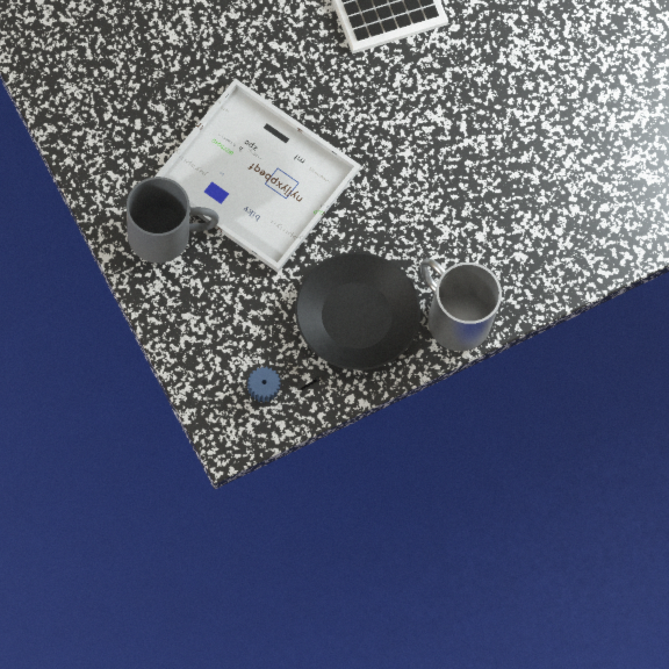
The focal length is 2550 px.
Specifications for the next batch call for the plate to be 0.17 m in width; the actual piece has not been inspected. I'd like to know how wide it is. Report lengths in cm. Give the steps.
Depth ≈ 315.2 cm
Edges: (295, 311), (419, 311)
Apparent span = 419 - 295 = 124 px
Actual span = depth · apparent span / focal length = 315.2 · 124 / 2550 = 15.3 cm
